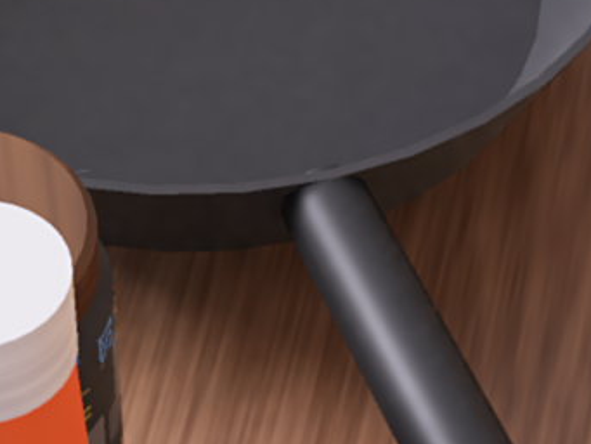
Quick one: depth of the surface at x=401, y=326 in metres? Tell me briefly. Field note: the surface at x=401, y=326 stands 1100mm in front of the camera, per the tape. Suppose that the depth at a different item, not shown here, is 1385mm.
That's given as 1.1 metres.
